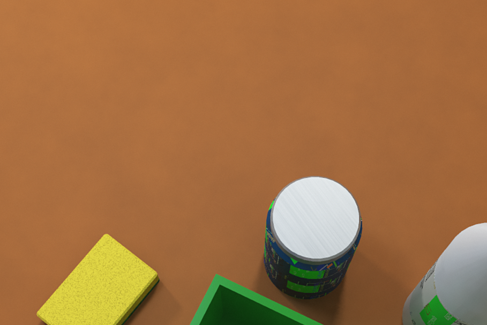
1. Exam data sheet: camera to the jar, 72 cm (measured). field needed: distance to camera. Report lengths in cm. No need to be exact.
72
